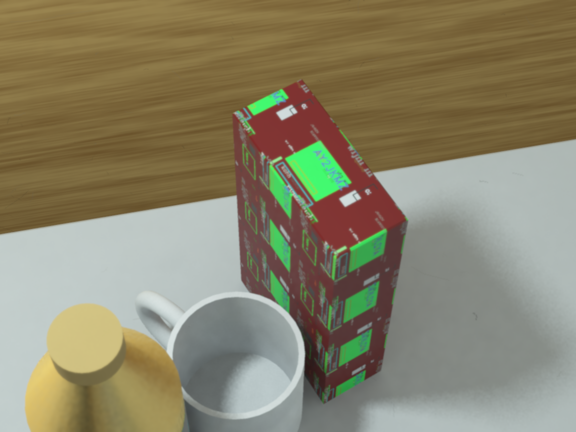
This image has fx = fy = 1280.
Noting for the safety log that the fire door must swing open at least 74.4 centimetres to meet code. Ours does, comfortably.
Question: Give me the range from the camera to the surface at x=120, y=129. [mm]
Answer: 996 mm.

